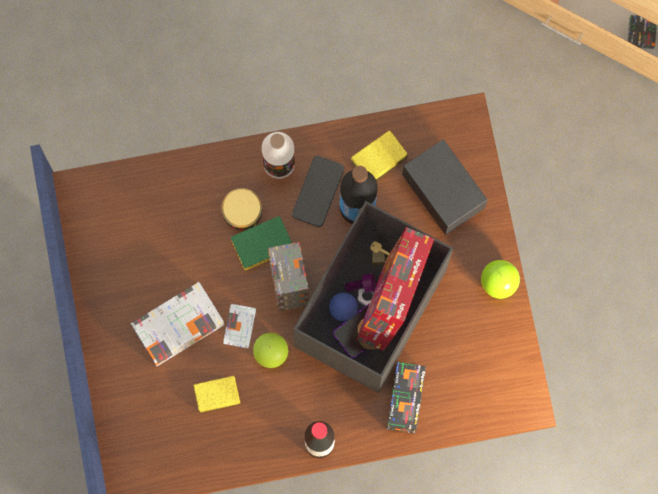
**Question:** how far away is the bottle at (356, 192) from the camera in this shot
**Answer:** 422 cm

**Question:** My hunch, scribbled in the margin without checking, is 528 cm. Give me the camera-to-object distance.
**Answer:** 422 cm

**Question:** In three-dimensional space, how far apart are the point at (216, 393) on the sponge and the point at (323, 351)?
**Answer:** 26 cm

